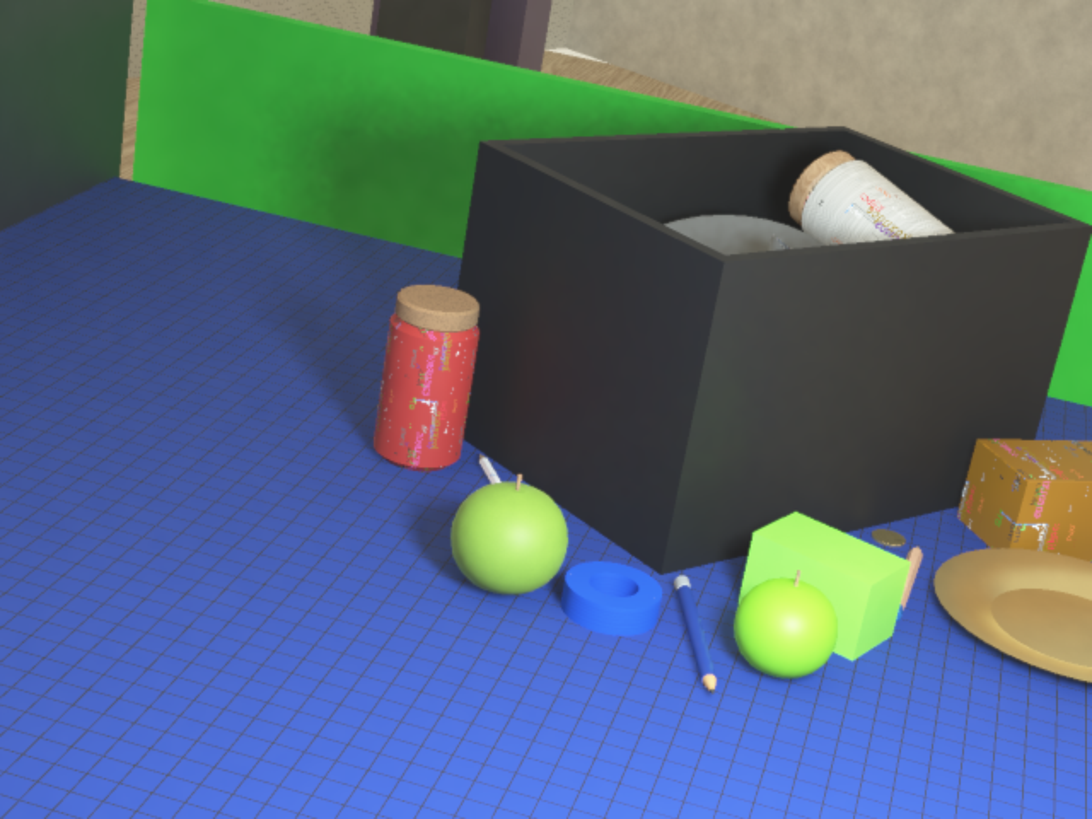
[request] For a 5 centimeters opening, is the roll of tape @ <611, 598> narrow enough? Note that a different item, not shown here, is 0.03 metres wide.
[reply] Nope.
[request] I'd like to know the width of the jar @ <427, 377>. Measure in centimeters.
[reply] 6 centimeters.
